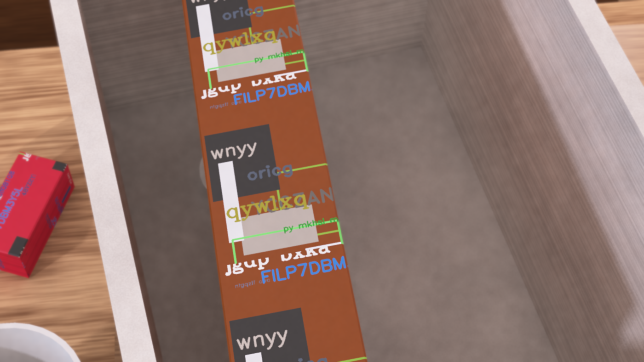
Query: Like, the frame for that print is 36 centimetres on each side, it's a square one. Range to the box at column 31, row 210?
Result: about 68 centimetres
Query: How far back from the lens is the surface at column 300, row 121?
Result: about 47 centimetres
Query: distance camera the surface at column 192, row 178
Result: about 72 centimetres
